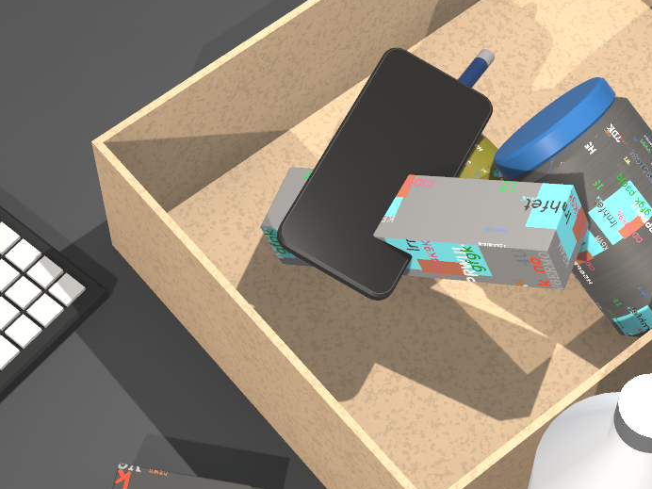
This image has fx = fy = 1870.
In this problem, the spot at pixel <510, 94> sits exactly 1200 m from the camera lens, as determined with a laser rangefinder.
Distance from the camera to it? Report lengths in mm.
I think there's been a mix-up: it looks like 1247 millimeters, not 1200 m.
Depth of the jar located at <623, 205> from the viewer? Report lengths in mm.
It's about 1075 millimeters away.
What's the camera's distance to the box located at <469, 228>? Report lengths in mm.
About 1059 millimeters.
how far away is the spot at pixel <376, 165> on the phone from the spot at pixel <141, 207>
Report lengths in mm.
Roughly 140 millimeters in a straight line.
